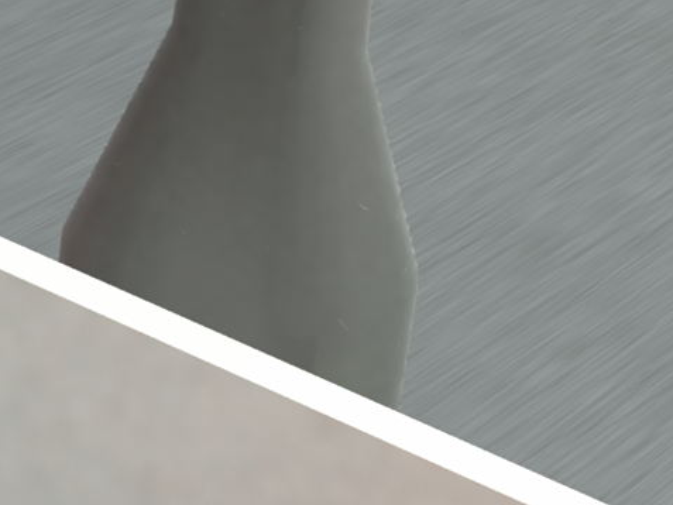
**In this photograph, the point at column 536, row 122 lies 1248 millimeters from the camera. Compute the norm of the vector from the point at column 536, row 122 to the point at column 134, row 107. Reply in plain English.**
The direct distance between the point at column 536, row 122 and the point at column 134, row 107 works out to 510 millimeters.

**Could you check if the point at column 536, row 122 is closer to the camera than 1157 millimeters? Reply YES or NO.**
NO

